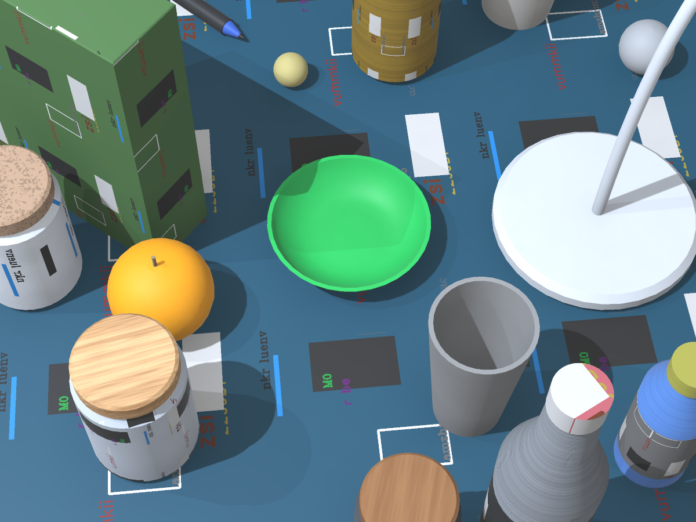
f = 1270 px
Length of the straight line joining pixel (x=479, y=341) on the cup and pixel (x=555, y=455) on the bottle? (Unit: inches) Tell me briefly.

8 inches or so.

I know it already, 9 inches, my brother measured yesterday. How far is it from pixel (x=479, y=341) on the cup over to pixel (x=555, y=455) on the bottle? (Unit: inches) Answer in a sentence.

It comes to 9 inches.

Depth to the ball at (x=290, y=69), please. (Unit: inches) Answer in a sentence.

It's 44 inches away.

